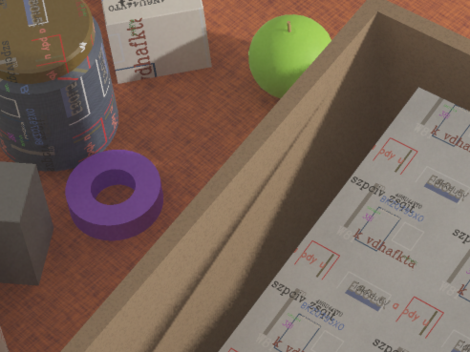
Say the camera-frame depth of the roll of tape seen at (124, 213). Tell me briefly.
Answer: Maybe 130.1cm.
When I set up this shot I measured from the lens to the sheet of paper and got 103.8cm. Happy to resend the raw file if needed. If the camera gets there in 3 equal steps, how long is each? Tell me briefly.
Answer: That comes to 34.6cm.
